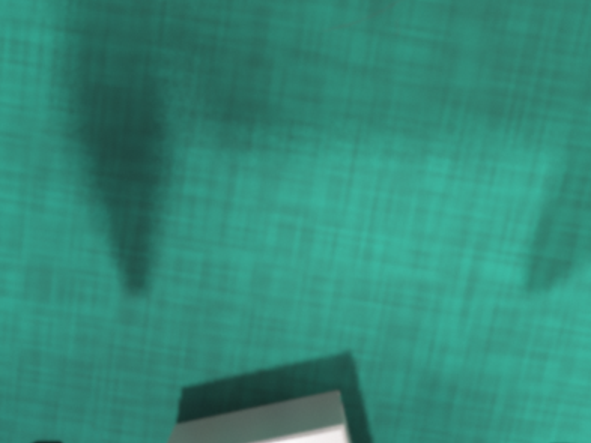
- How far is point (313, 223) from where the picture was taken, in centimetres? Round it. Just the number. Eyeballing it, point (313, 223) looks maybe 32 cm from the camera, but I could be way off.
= 16
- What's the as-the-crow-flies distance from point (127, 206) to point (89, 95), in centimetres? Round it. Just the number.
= 3
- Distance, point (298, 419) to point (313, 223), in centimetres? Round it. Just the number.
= 5
